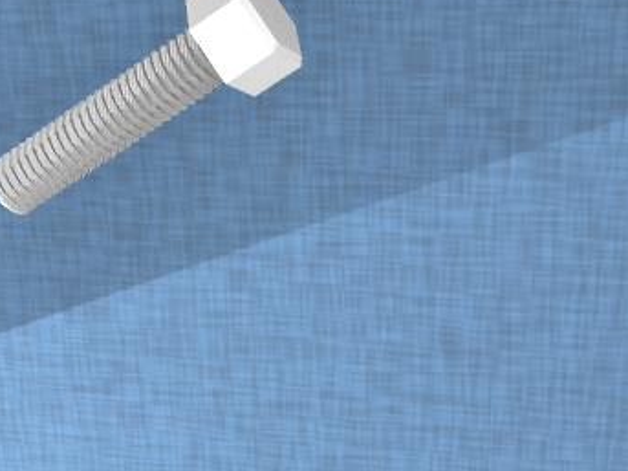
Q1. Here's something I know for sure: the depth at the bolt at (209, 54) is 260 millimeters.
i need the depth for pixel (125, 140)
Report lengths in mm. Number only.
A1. 279

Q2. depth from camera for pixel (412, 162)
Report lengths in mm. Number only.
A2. 287

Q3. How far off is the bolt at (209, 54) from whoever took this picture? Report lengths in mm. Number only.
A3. 260

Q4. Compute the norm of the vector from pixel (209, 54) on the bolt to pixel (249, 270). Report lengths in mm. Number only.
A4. 66

